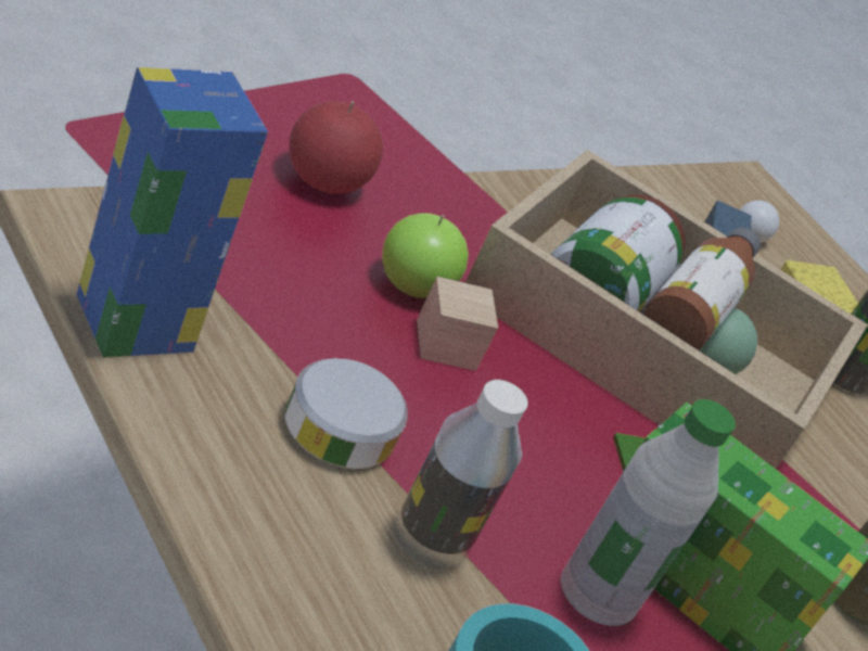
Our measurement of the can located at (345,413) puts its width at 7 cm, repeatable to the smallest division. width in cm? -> 7 cm
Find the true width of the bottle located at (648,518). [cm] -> 5 cm
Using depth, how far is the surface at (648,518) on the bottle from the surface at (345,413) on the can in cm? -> 19.4 cm
